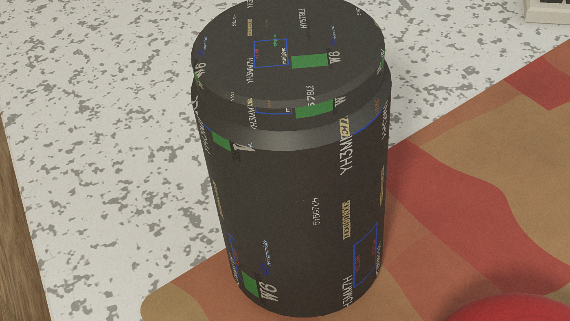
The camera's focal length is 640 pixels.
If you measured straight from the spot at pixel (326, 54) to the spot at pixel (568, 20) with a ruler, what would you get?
roughly 32.2 centimeters
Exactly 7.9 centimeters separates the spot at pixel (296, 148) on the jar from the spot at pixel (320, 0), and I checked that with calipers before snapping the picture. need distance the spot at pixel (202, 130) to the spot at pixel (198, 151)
roughly 17.9 centimeters
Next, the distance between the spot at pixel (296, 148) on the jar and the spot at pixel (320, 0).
7.9 centimeters
